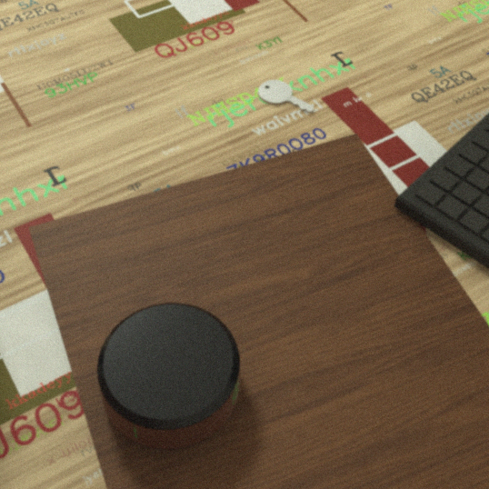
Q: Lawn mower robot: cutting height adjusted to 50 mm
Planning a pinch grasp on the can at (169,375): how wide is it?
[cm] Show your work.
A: Distance ≈ 49.7 cm
Edges: (97, 376), (239, 376)
Span in the image = 239 - 97 = 142 px
Focal length ≈ 850 px
Actual span = distance * span in the image / focal length = 49.7 * 142 / 850 = 8.3 cm
